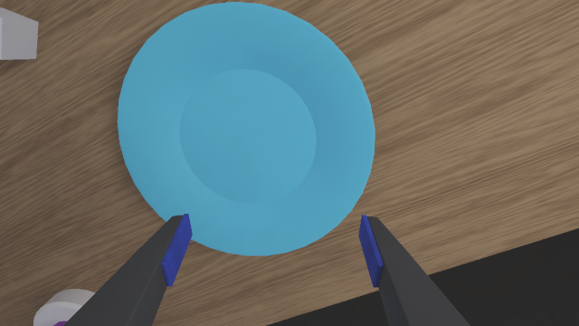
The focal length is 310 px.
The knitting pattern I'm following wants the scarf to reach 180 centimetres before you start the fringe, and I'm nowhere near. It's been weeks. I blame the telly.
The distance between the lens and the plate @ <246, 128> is 23 centimetres.
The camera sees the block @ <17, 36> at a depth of 21 centimetres.
